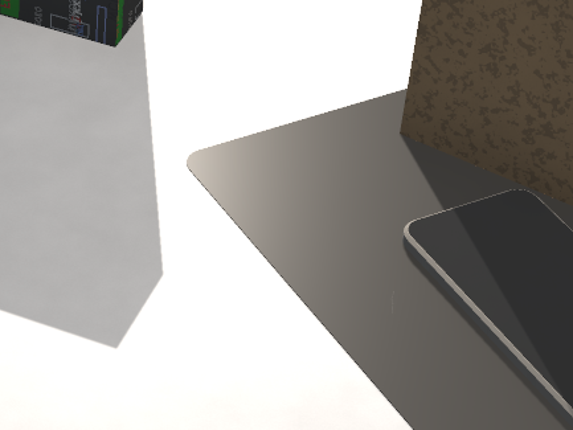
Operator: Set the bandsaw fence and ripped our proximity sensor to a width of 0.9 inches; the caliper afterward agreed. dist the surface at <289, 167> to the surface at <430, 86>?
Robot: 3.2 inches
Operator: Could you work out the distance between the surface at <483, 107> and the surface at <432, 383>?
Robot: 6.5 inches
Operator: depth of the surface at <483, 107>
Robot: 39 inches
